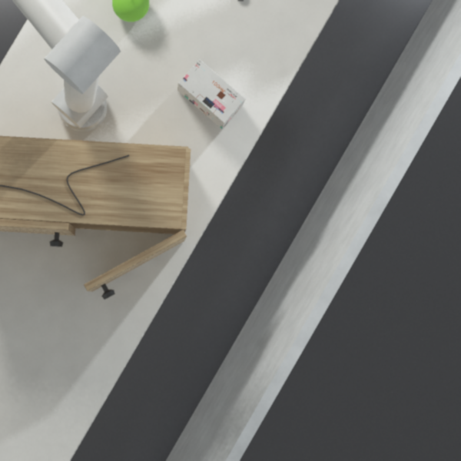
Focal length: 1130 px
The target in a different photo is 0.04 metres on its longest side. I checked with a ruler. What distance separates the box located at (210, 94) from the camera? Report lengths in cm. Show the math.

Actual span ≈ 12.4 cm
Edges: (186, 73), (233, 113)
Apparent span = √((233 − 186)² + (113 − 73)²) = 62 px
Distance = focal length × actual span / apparent span = 1130 × 12.4 / 62 = 226.0 cm
